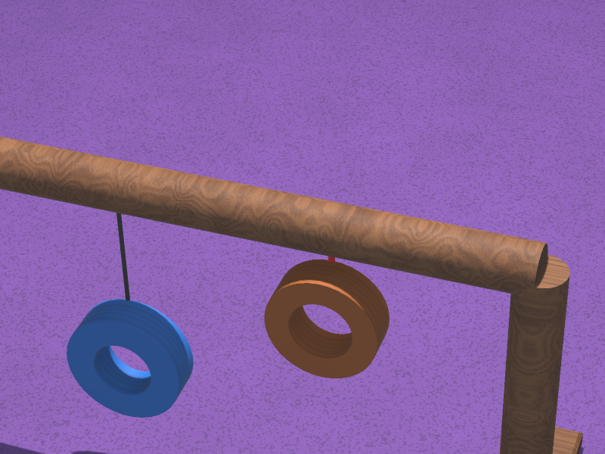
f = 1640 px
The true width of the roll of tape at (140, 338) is 6.1 centimeters.
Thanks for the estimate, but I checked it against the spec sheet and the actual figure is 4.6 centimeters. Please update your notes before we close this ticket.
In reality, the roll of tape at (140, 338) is 4.6 centimeters wide.
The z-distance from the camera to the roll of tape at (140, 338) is 61.3 centimeters.
